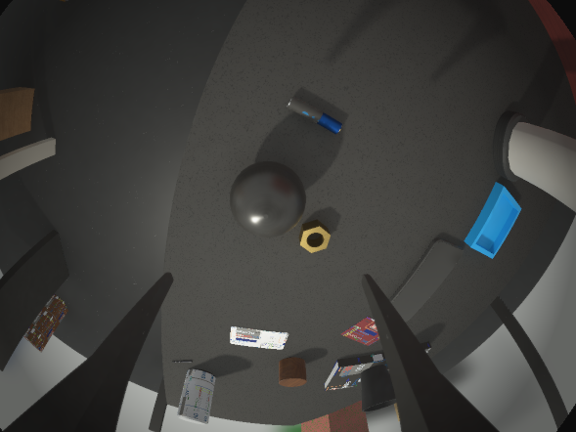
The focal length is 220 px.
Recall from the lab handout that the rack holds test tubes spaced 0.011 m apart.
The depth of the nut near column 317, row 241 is 0.206 m.
